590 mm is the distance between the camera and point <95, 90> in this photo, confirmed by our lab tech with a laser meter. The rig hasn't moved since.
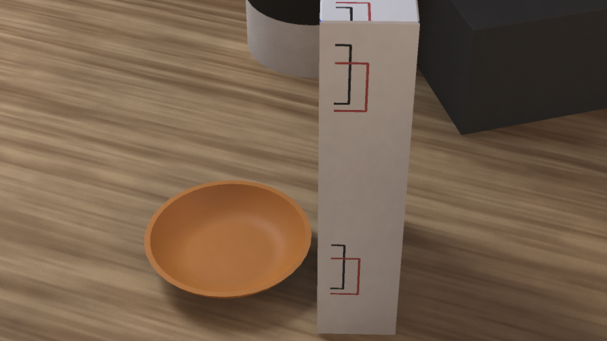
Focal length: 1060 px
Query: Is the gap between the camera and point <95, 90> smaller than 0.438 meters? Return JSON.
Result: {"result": false}
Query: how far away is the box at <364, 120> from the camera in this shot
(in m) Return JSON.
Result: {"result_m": 0.379}
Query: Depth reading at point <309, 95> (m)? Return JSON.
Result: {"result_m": 0.586}
